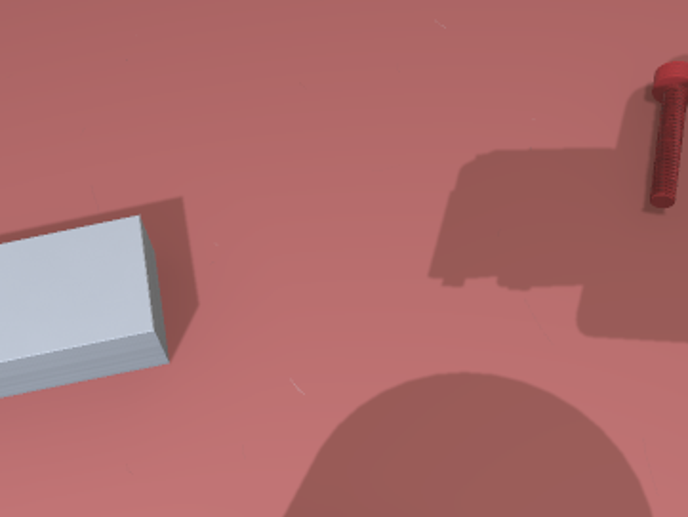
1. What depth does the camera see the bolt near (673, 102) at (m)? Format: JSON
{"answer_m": 0.356}
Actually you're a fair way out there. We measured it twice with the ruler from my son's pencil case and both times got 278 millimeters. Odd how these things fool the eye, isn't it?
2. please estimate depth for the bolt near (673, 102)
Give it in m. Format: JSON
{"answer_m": 0.278}
